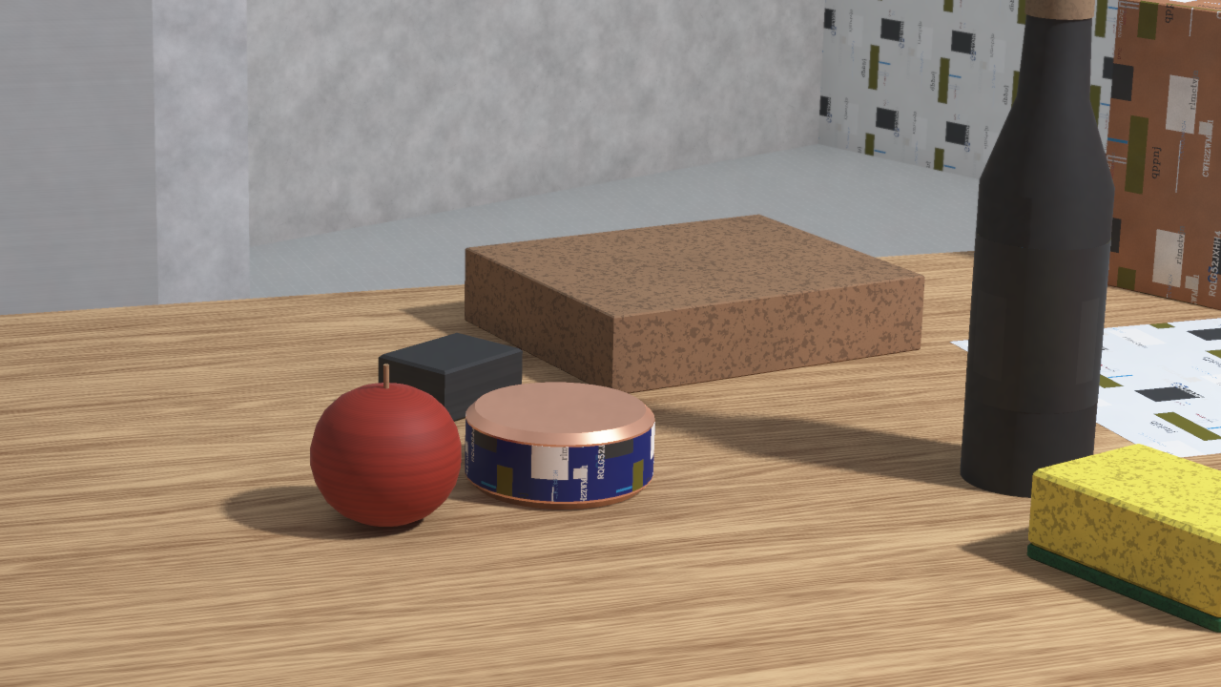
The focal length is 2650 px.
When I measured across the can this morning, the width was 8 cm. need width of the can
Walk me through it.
Physical size ≈ 8.0 cm (given)
There's nothing to calculate: the width is 8.0 cm.
